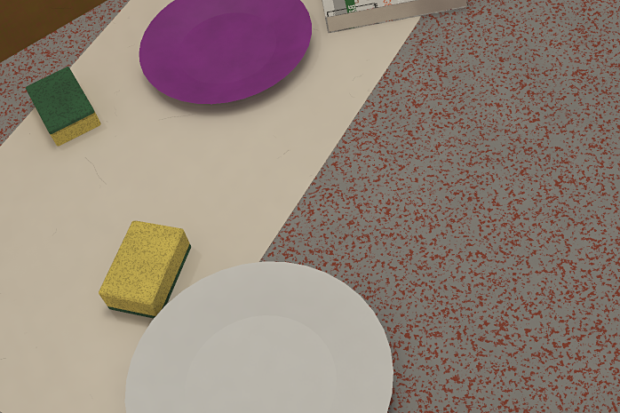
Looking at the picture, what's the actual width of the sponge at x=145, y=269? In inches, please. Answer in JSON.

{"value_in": 2.8}

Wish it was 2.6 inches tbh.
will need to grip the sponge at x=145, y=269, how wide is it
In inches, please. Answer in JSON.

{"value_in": 2.8}

